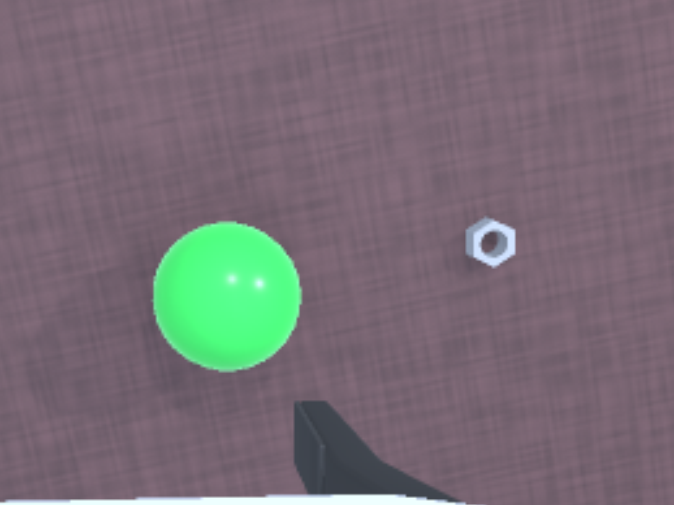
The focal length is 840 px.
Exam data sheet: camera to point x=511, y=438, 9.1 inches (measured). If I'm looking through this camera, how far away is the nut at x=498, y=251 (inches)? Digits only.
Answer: 8.6
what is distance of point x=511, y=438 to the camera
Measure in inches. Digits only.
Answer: 9.1
